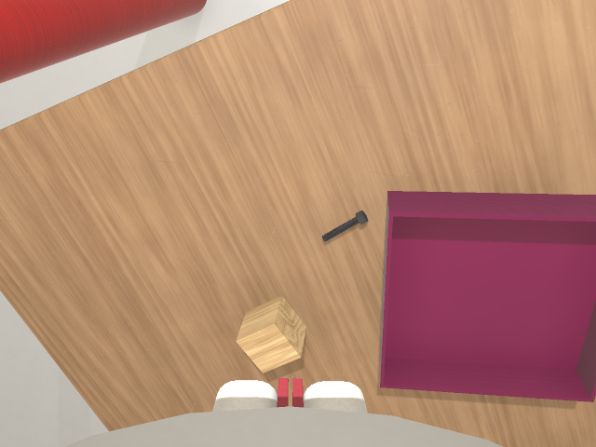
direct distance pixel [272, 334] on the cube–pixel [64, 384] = 1497 millimetres.
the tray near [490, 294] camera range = 415 millimetres.
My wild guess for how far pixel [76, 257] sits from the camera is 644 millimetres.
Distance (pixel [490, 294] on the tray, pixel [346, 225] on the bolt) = 131 millimetres.
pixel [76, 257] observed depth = 455 millimetres.
